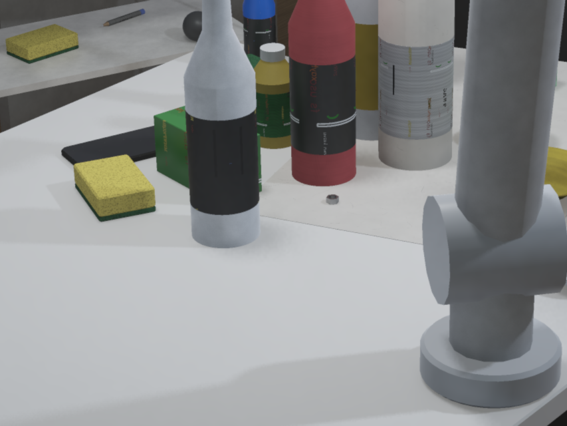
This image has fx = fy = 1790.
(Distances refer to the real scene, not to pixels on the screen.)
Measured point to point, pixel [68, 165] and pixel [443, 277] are 2.2 ft apart.
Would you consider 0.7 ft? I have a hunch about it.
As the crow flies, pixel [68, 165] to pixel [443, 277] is 2.2 ft.
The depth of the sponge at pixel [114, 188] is 6.6 ft.
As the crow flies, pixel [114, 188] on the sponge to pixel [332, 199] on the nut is 0.8 ft.
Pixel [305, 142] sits 6.8 ft from the camera.
